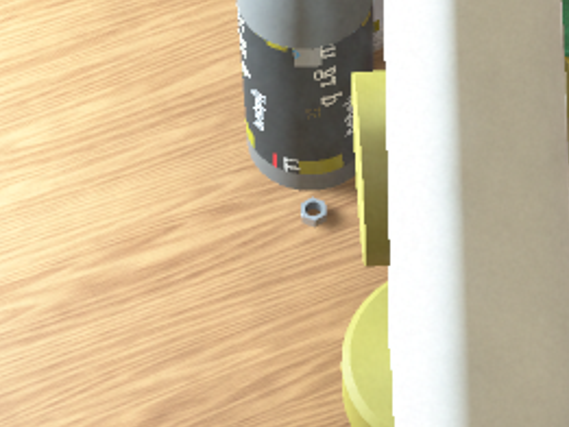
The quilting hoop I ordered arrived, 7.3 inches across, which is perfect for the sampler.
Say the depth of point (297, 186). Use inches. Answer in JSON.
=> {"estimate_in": 56.6}
